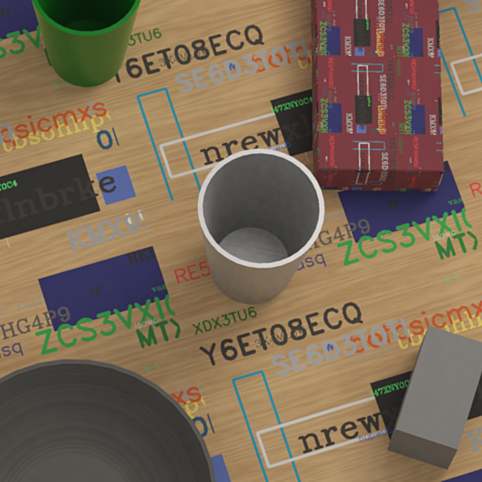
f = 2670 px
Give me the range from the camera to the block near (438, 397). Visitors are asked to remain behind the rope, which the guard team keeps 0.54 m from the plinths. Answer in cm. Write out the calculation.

True span ≈ 8.7 cm
Opposite edges: (419, 460), (458, 335)
Span in the image = sqrt((458 - 419)^2 + (460 - 335)^2) = 131 px
Distance = focal length * true span / span in the image = 2670 * 8.7 / 131 = 177.3 cm
